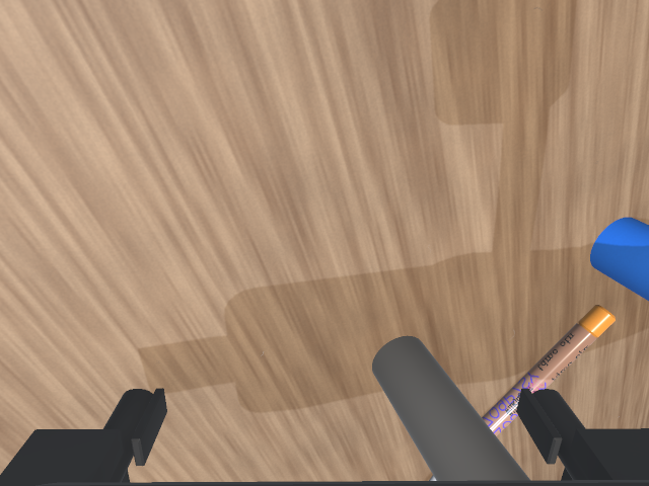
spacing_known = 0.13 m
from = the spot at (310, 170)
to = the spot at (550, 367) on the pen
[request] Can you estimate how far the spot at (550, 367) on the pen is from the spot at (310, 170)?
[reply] 0.13 m
